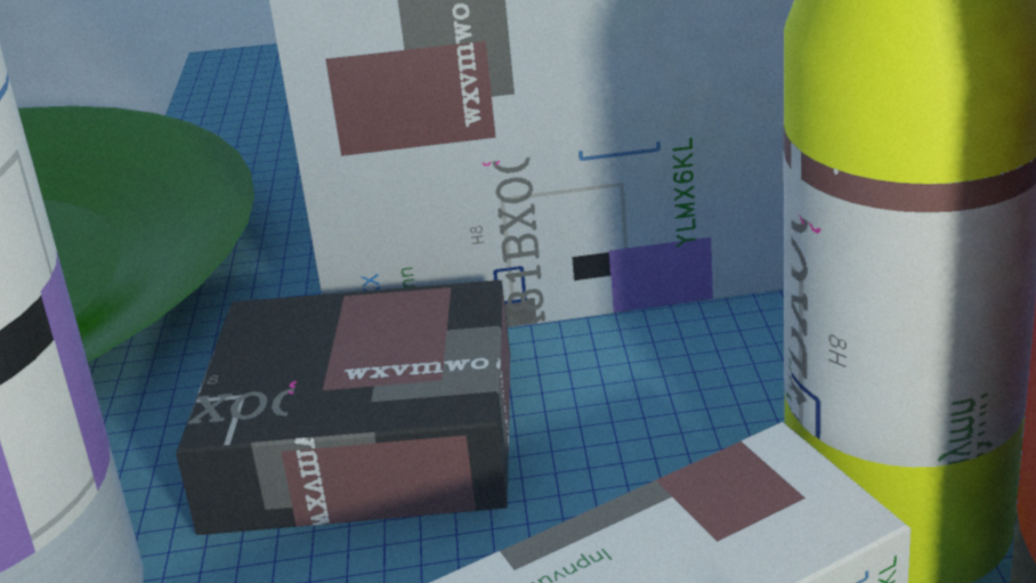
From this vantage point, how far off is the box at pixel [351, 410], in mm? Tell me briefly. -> I'd say 361 millimeters.
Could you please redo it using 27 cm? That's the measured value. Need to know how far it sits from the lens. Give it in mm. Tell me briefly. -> No need to estimate: it's 270 millimeters.
